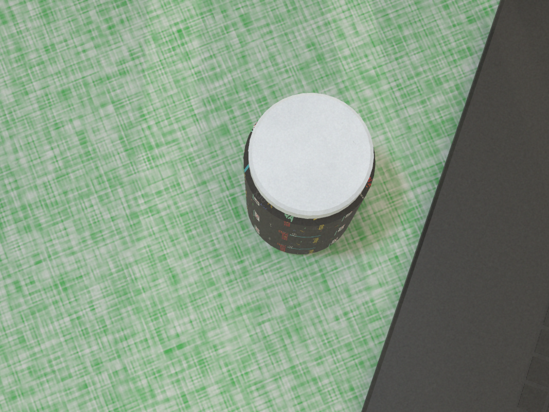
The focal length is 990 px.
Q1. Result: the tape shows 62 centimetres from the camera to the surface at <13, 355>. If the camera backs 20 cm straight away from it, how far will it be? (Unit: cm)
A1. 82 cm.

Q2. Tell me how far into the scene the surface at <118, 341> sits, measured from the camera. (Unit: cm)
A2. 62.2 cm.

